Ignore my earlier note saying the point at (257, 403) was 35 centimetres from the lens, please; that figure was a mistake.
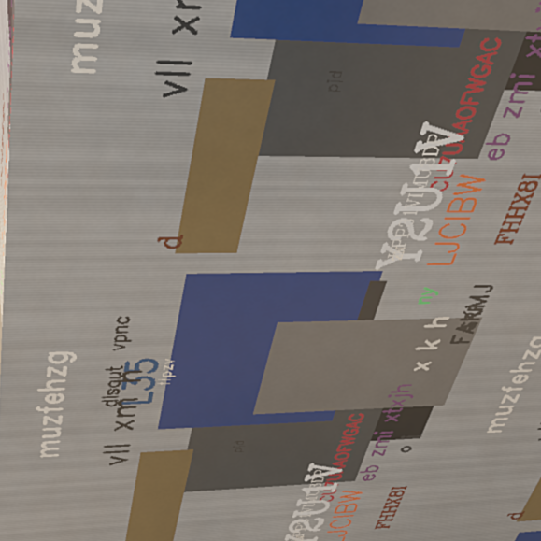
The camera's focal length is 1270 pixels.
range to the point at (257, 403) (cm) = 25.6
